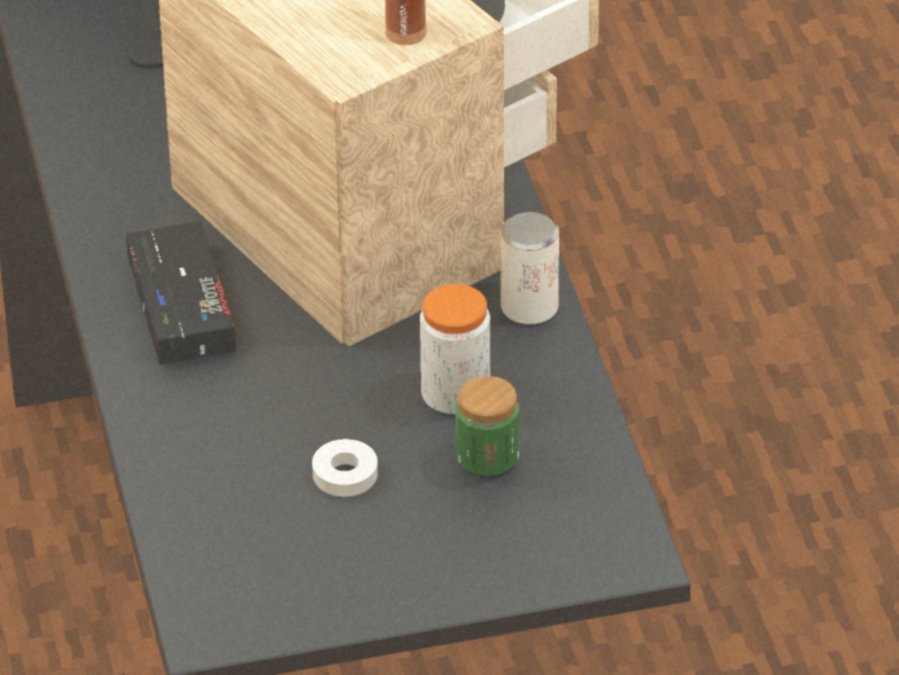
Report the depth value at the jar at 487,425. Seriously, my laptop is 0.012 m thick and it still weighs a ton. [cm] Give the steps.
Real size ≈ 6.8 cm
Edge pixels: (456, 425), (518, 425)
Apparent size = 518 − 456 = 62 px
Focal length ≈ 4240 px
Distance = focal length × real size / apparent size = 4240 × 6.8 / 62 = 465.0 cm
